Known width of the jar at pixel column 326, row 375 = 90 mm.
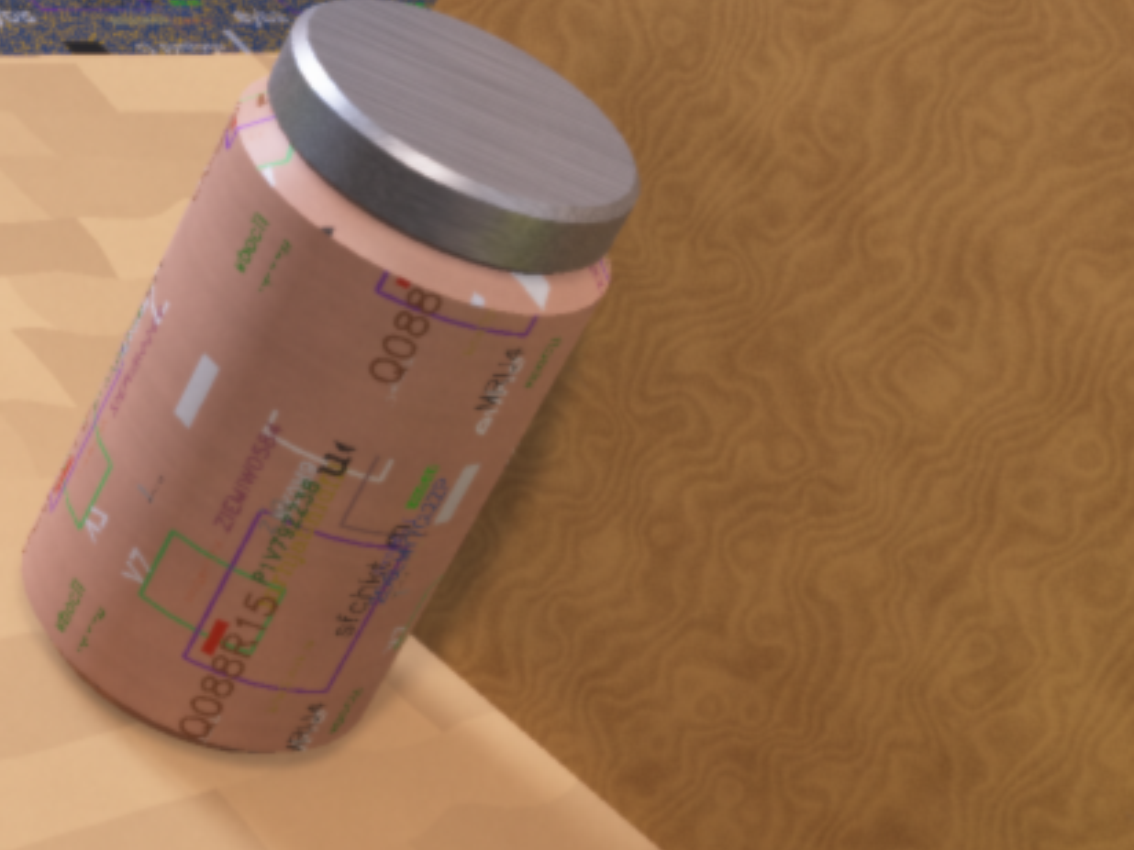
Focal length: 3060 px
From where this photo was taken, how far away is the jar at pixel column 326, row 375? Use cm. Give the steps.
Actual span ≈ 9.0 cm (given)
Opposite edges: (146, 293), (500, 470)
Span in pixels = √((500 - 146)² + (470 - 293)²) = 396 px
Depth = focal length × actual span / span in pixels = 3060 × 9.0 / 396 = 69.5 cm
